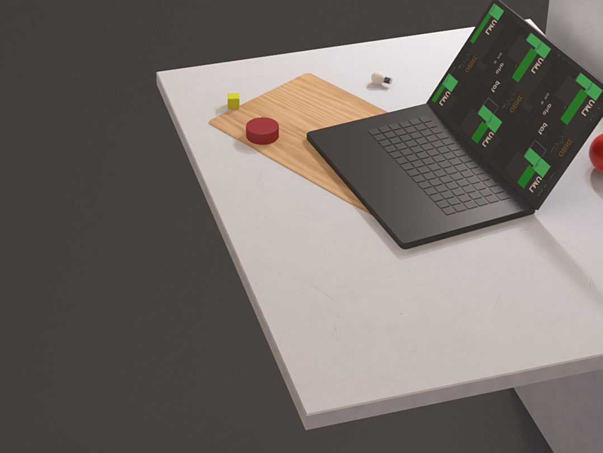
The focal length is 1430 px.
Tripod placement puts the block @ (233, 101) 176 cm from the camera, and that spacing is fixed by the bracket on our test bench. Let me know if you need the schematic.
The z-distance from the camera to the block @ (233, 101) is 176 cm.
